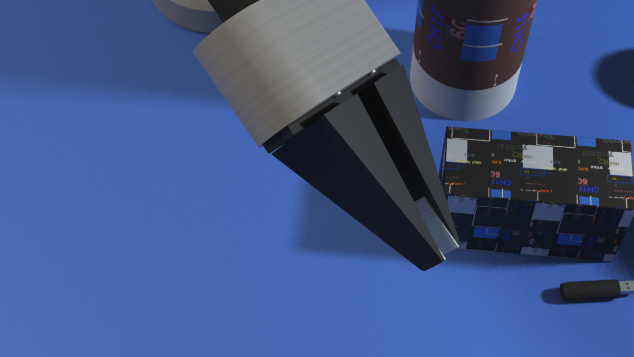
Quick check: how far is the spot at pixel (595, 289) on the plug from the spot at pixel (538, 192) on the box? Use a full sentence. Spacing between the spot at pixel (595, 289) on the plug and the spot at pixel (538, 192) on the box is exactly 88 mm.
Going straight from the spot at pixel (595, 289) on the plug to the spot at pixel (538, 192) on the box covers 88 mm.

